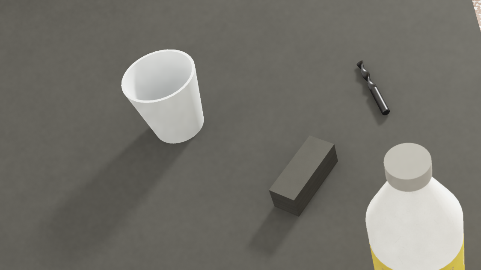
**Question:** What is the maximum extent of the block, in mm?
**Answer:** around 82 millimetres

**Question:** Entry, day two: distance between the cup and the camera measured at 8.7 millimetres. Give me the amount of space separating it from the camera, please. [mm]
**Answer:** It looks closer to 814 millimetres, so I'd double-check that 8.7 millimetres.

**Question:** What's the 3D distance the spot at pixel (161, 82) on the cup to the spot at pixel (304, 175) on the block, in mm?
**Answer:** Roughly 217 millimetres.

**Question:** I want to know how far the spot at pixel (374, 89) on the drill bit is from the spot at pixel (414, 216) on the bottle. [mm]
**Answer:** approx 329 millimetres

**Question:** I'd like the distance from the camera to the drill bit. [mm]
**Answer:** It's 784 millimetres away.

